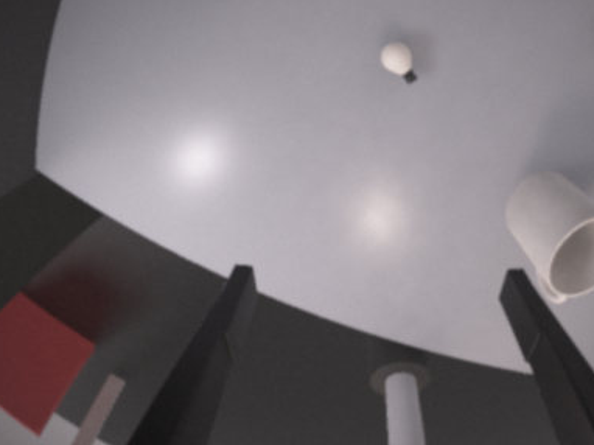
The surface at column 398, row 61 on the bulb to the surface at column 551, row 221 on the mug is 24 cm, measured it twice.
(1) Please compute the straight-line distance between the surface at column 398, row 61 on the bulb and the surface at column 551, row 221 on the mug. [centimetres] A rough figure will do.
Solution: 24 cm
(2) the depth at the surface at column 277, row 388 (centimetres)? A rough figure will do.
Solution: 224 cm
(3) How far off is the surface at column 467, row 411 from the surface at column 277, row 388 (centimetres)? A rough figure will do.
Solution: 137 cm
